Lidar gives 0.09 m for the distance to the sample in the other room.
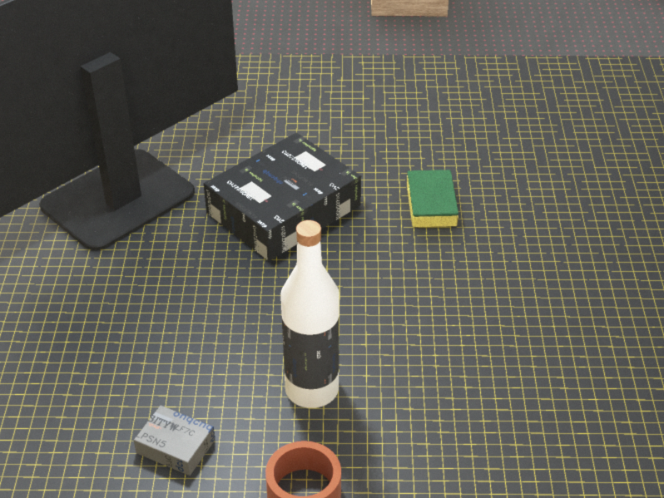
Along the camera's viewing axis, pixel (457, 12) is 3.92 m out.
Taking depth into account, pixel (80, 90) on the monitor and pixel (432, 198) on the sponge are 0.58 m apart.
